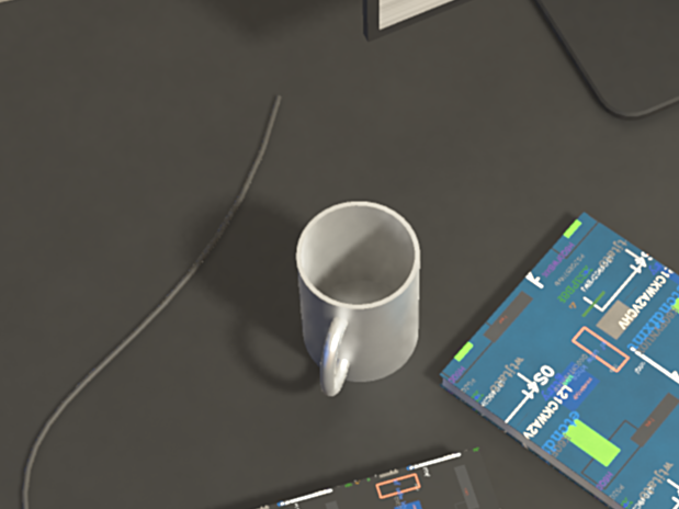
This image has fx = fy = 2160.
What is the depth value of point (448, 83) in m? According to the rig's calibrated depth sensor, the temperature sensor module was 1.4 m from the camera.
1.66 m.
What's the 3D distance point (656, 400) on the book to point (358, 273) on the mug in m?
approx 0.23 m
